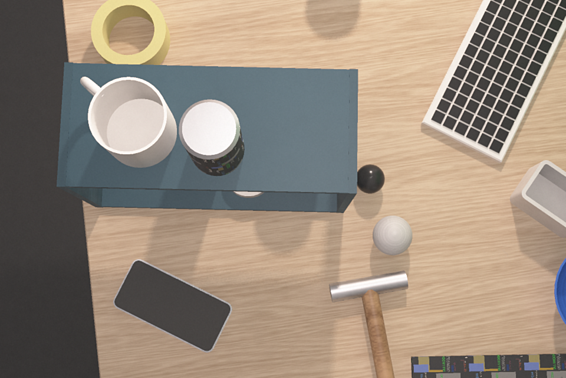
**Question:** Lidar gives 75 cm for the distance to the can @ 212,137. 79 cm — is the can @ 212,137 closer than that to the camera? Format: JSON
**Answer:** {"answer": true}

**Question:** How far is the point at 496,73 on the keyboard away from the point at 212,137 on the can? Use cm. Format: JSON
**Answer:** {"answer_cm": 45.9}

